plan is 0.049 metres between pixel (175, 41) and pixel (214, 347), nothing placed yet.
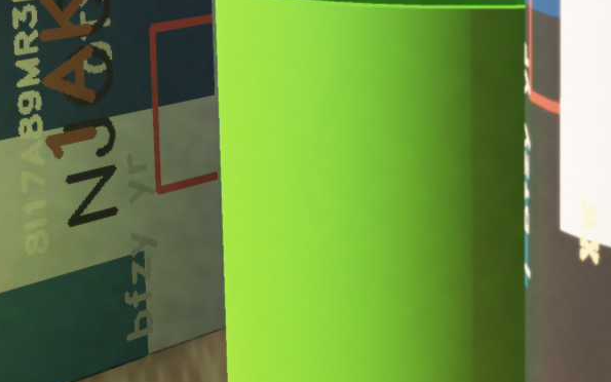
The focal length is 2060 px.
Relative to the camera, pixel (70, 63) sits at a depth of 0.384 metres.
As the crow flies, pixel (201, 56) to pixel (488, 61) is 0.152 metres.
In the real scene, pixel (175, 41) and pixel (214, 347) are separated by 0.062 metres, point to point.
